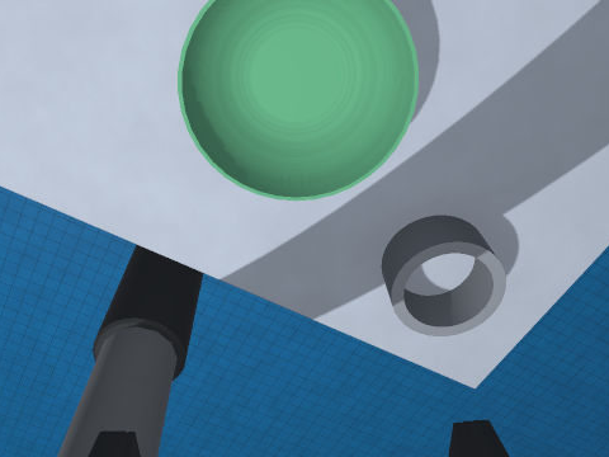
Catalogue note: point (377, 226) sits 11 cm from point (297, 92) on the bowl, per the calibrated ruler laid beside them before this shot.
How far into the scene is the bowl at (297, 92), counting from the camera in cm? 33
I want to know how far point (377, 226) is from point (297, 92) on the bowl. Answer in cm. 11
